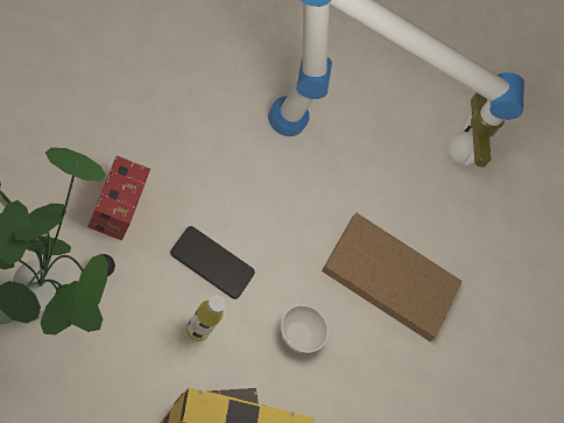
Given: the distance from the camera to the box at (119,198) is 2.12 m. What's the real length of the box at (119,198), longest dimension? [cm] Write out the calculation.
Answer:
Depth = 212.0 cm (as stated)
Edge pixels: (105, 233), (133, 162)
Apparent span = sqrt((133 - 105)^2 + (233 - 162)^2) = 76 px
Focal length ≈ 1150 px
True span = depth * apparent span / focal length = 212.0 * 76 / 1150 = 14.0 cm
